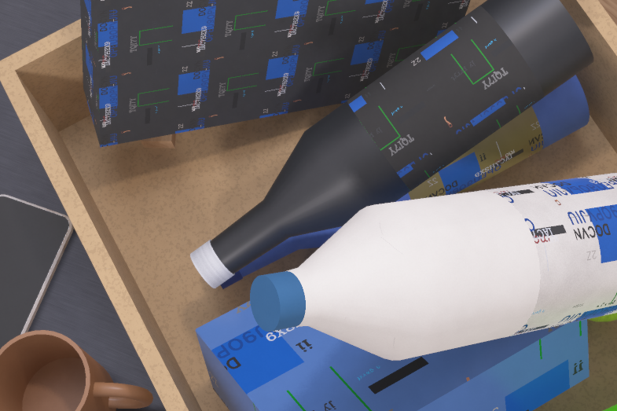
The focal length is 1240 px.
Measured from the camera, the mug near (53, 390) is 940 millimeters away.
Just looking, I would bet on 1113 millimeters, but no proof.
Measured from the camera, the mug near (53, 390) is 940 millimeters away.
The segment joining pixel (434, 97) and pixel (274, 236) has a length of 145 millimeters.
